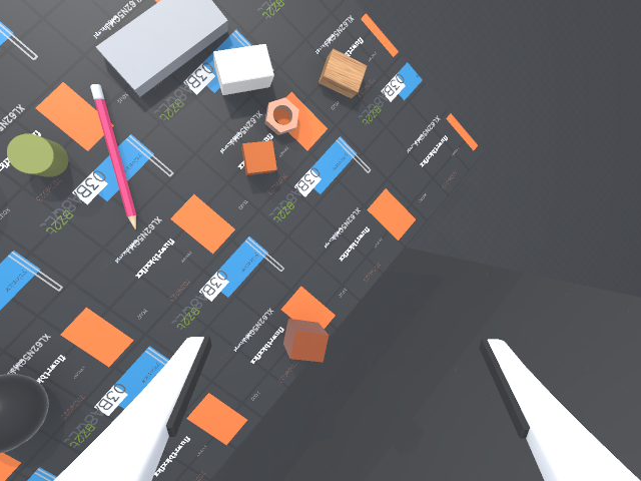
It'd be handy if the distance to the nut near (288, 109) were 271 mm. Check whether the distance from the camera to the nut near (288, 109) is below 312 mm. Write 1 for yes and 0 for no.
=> 0
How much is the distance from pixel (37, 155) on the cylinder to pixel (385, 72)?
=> Approximately 358 mm
